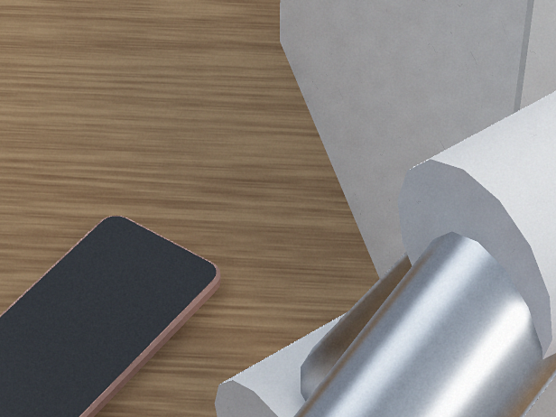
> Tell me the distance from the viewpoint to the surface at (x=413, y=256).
around 0.587 metres
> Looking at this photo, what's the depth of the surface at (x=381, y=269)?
around 0.956 metres
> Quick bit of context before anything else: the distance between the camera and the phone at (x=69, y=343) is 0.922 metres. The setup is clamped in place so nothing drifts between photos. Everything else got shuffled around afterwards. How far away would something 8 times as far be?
7.376 metres
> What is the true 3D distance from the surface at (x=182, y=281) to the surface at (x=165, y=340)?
around 0.034 metres
